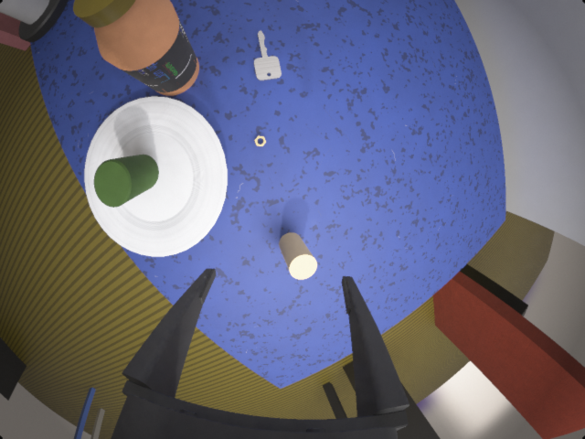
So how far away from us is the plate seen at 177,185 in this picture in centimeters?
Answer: about 19.8cm
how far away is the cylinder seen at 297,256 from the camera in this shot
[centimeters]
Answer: about 19.6cm
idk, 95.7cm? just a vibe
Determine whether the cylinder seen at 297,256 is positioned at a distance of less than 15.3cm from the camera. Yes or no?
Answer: no
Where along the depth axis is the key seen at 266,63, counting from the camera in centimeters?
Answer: about 18cm
